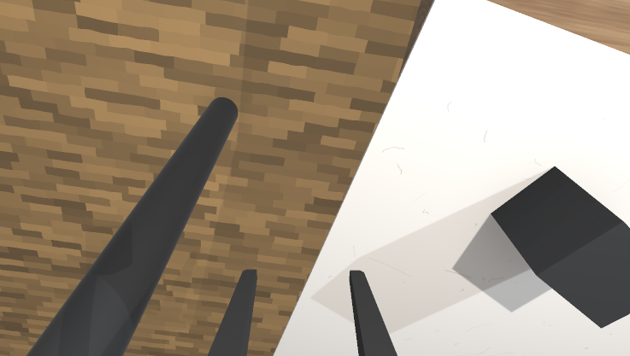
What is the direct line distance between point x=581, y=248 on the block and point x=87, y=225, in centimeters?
about 148.8 centimeters
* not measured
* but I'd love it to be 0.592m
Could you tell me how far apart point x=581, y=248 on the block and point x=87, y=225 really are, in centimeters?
about 148.8 centimeters
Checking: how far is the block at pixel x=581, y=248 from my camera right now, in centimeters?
about 18.2 centimeters
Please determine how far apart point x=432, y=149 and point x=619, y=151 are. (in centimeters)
about 10.7 centimeters
